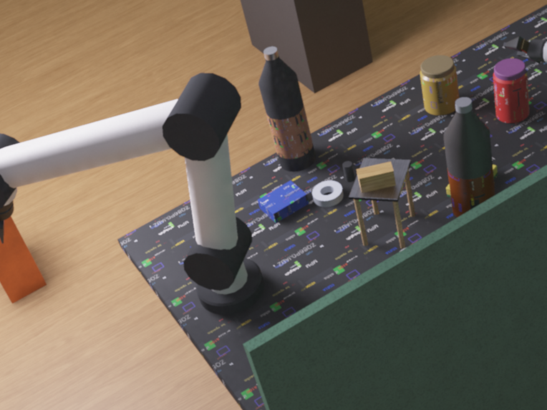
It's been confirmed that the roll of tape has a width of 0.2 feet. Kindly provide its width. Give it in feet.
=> 0.2 feet
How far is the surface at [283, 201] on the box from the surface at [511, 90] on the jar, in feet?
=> 1.7 feet
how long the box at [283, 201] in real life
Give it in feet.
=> 0.3 feet
